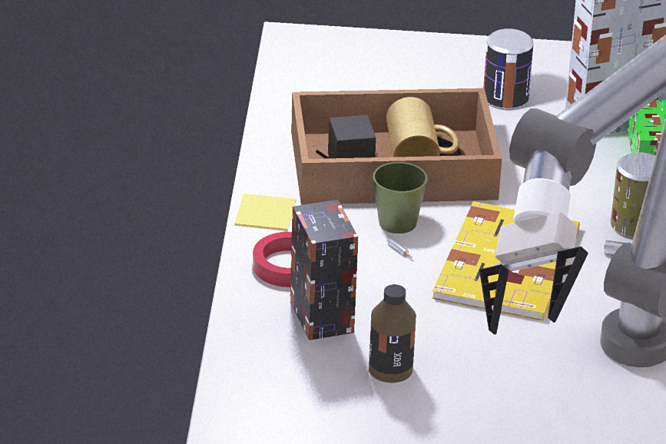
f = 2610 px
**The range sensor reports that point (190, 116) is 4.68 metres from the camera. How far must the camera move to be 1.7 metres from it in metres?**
2.98 metres

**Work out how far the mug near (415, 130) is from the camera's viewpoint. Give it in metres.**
3.32 metres

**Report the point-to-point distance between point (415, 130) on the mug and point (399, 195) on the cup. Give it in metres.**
0.15 metres

